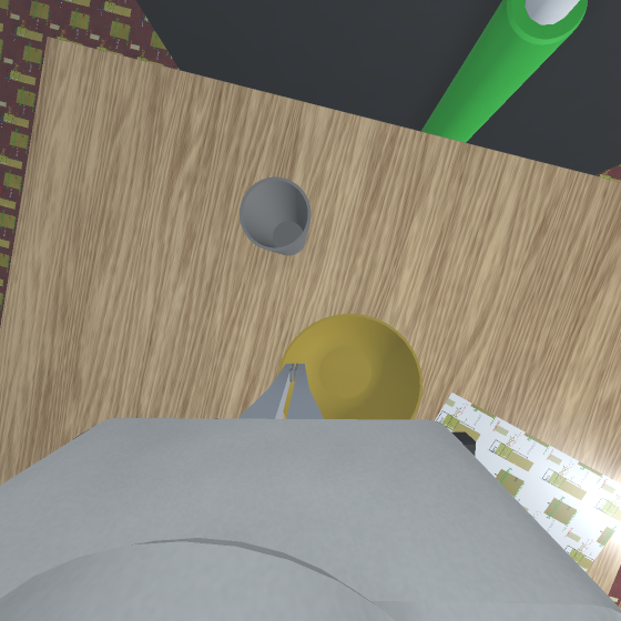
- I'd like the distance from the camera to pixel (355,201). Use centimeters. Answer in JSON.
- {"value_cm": 31.9}
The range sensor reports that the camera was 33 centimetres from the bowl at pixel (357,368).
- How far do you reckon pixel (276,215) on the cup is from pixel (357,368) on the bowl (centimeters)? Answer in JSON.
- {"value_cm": 22.6}
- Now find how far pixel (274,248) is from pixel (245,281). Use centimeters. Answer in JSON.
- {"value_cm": 11.7}
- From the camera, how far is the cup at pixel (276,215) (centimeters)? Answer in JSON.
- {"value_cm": 29.6}
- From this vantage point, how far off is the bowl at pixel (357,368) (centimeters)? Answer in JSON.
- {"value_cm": 33}
